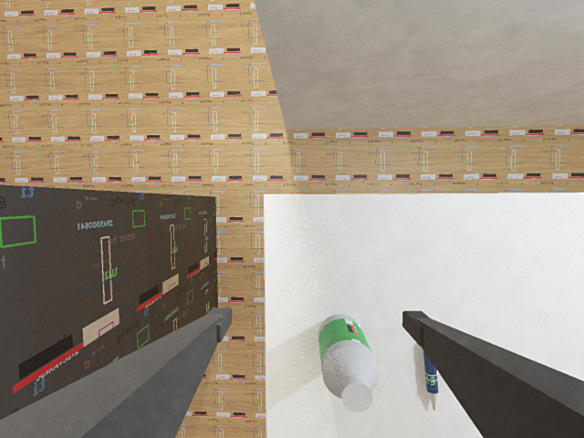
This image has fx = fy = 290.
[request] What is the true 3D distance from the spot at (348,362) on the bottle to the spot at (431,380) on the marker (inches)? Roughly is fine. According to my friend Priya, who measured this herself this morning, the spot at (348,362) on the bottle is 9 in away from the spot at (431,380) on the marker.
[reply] 9
